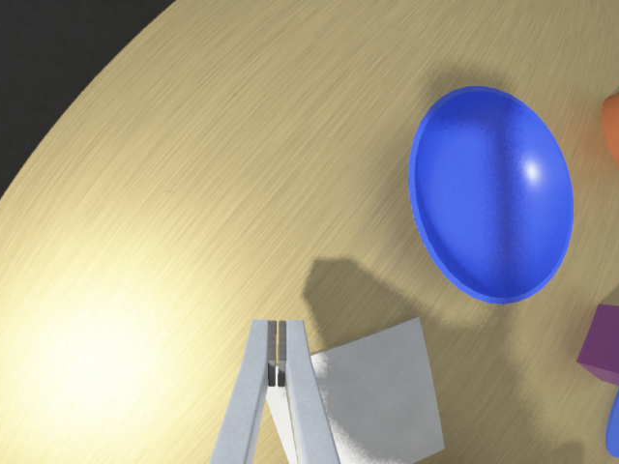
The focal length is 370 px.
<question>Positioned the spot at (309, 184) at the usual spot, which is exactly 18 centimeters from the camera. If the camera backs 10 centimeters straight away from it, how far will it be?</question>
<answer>28 centimeters.</answer>
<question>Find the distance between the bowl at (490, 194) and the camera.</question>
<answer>About 19.3 centimeters.</answer>
